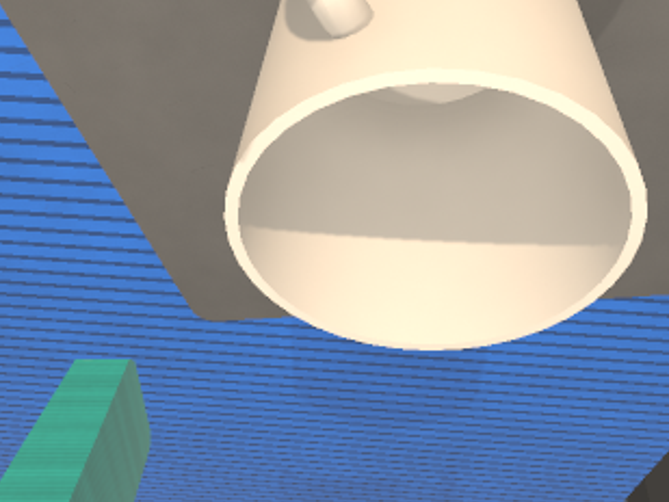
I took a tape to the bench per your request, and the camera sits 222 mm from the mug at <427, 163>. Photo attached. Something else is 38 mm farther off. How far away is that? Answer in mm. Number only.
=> 260
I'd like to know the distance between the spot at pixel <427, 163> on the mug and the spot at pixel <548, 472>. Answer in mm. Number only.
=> 375
